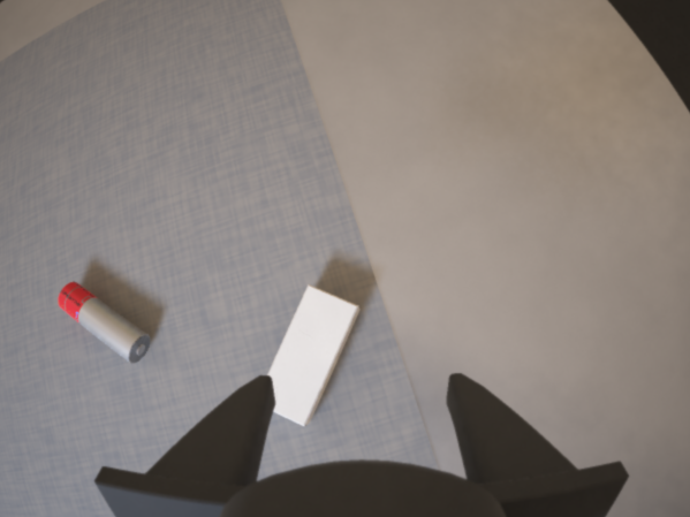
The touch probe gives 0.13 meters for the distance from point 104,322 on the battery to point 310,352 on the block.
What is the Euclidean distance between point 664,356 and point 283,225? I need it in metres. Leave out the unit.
0.262
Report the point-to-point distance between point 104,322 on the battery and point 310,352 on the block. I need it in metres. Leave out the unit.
0.13
